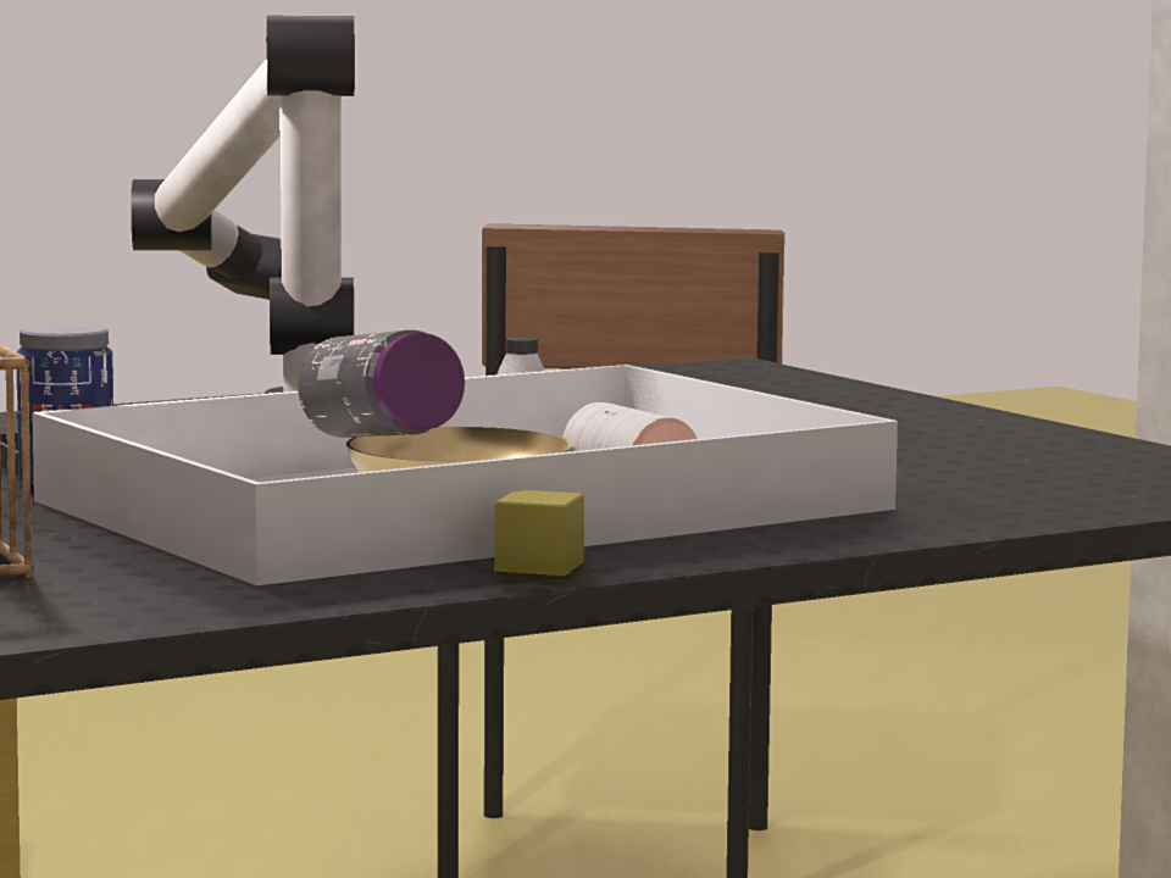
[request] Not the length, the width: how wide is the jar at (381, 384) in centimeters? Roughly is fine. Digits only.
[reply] 8
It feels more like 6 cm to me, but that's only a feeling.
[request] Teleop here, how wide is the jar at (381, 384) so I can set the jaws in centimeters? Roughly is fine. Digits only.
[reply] 8
